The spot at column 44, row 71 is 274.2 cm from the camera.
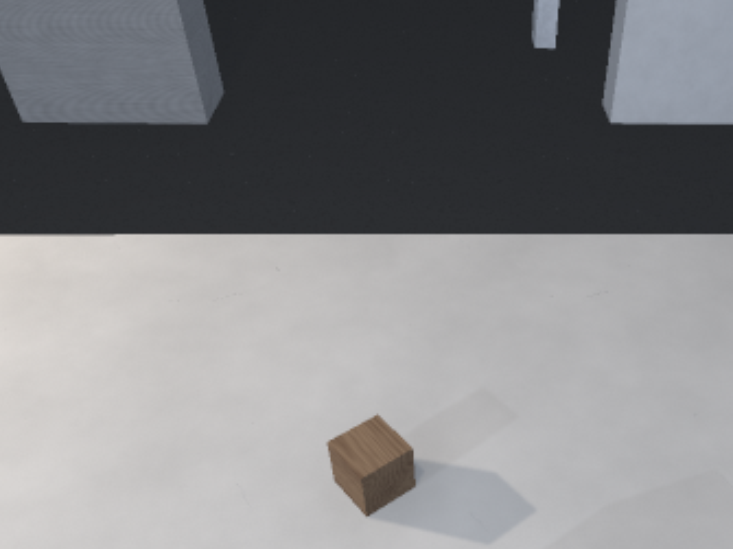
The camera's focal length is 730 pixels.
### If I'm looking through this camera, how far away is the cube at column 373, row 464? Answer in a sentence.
That's 34.1 cm.

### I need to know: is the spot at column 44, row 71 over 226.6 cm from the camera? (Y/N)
Y

